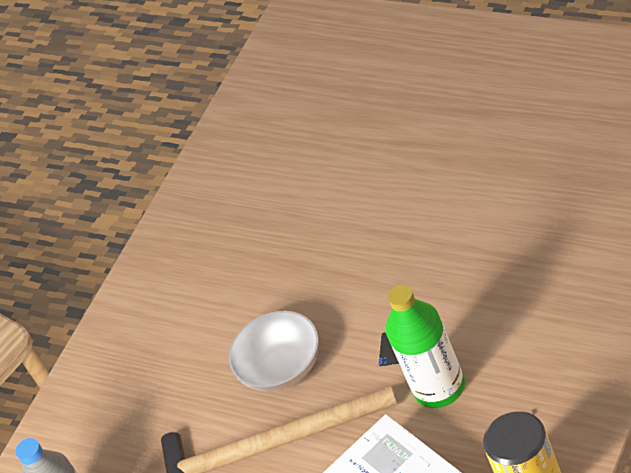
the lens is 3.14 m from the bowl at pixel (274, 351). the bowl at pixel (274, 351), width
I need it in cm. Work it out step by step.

Distance from the camera = 314.0 cm, as given
Edge pixels: (232, 372), (316, 331)
Span in pixels = sqrt((316 - 232)**2 + (372 - 331)**2) = 93 px
Focal length ~ 1950 px
Physical span = distance from the camera * span in pixels / focal length = 314.0 * 93 / 1950 = 15.0 cm
